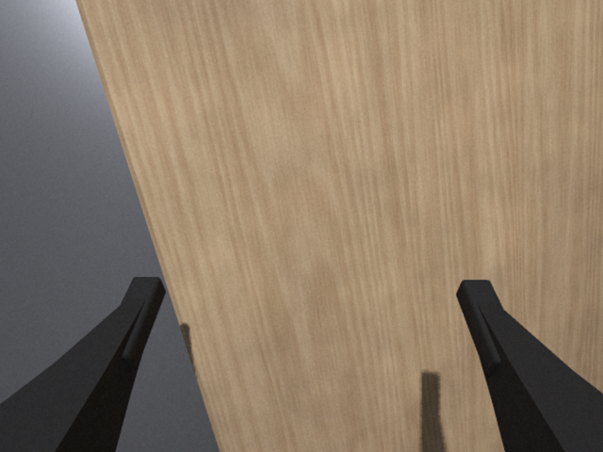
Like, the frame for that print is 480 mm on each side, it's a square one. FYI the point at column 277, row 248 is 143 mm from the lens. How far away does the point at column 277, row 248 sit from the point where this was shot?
143 mm
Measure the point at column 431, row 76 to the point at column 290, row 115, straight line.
Approx. 59 mm
